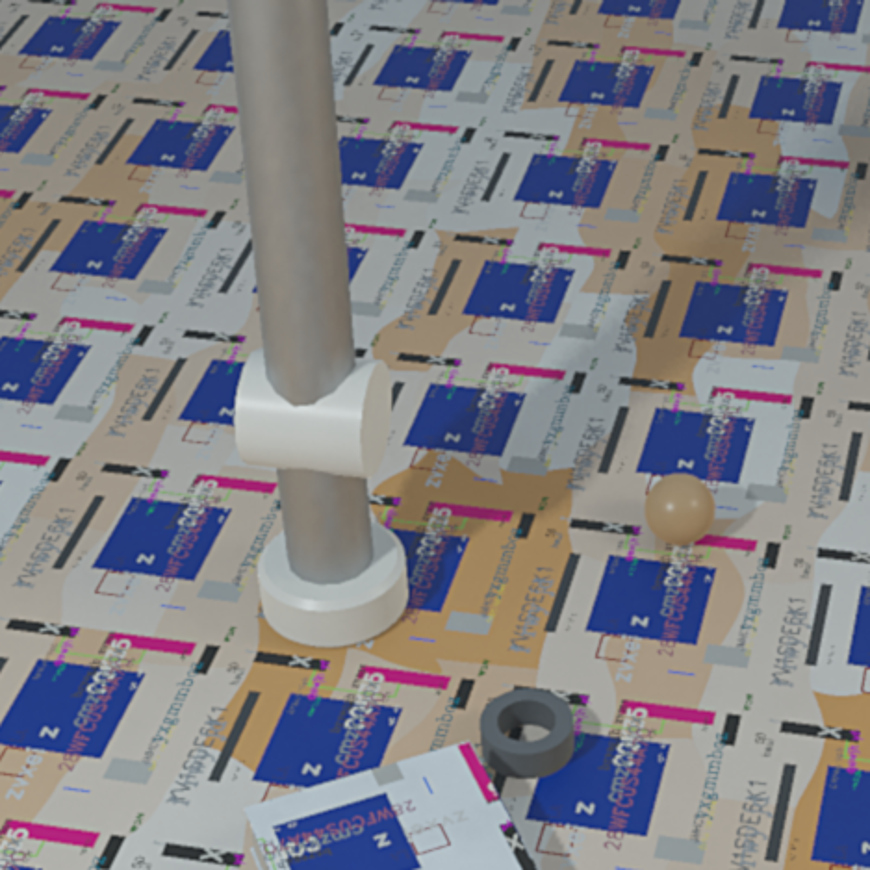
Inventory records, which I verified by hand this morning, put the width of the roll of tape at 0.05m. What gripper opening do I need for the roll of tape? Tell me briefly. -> 0.05m
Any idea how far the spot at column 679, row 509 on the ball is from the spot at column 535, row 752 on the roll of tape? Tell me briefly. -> 0.2m
